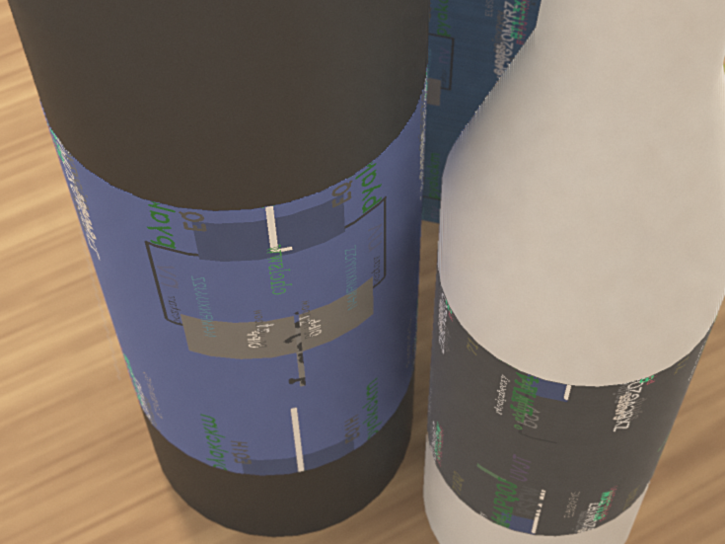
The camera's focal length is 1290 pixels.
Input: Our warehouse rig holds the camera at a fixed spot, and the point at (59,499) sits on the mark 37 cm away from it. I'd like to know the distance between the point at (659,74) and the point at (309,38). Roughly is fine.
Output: roughly 6 cm
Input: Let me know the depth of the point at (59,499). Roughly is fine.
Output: 37 cm
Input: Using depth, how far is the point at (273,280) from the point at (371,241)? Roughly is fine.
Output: roughly 2 cm
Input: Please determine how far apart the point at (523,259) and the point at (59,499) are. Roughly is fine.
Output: roughly 19 cm
